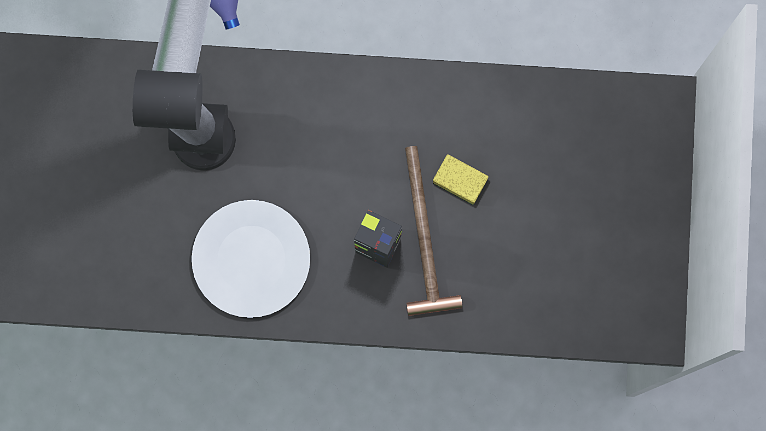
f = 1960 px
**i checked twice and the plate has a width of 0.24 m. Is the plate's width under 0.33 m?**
yes

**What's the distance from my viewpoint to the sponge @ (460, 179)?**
about 4.01 m

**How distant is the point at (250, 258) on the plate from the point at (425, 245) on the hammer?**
about 0.36 m

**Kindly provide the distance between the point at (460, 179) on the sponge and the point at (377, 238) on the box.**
about 0.28 m

